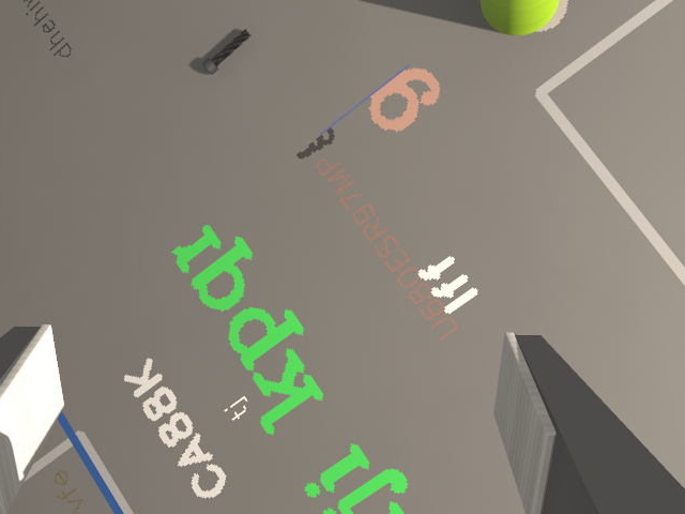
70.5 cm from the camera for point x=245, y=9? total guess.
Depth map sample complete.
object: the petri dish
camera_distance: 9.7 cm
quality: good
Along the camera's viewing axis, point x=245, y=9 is 30.4 cm out.
